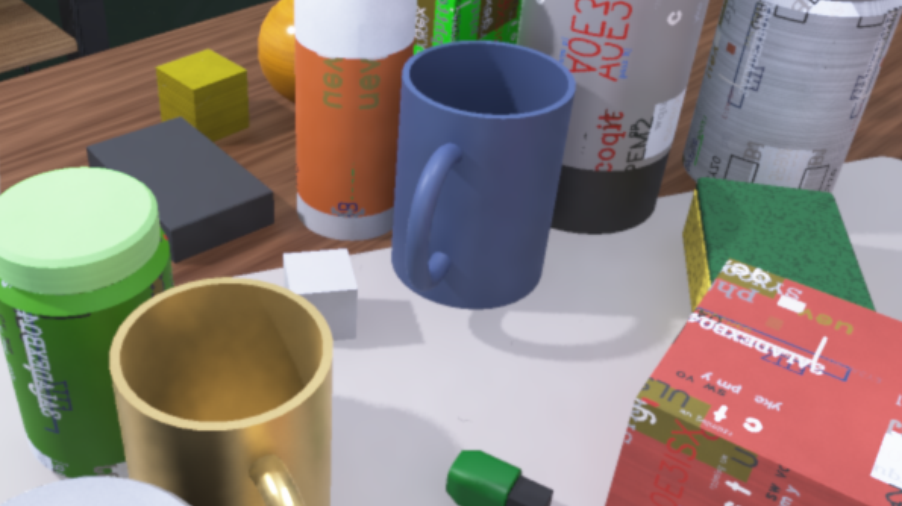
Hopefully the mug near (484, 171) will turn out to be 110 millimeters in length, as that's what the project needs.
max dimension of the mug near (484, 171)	127 millimeters.
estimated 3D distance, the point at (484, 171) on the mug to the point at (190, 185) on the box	170 millimeters.
